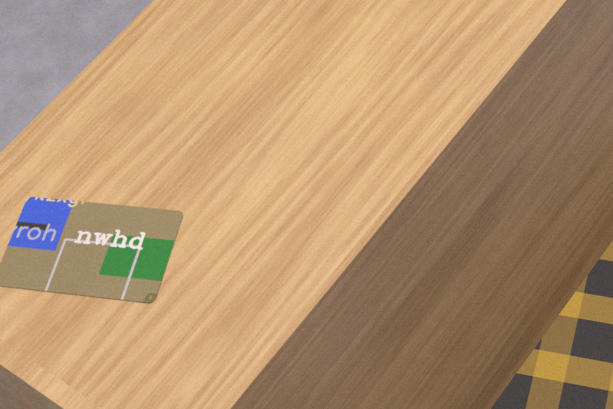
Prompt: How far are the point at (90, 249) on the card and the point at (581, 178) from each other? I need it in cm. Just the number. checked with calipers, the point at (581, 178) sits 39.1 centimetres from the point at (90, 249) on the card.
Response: 39.1

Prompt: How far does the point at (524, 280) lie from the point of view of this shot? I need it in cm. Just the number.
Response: 97.7

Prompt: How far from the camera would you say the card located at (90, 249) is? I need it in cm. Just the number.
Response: 76.2

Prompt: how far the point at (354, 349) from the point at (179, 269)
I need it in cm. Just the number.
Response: 11.6

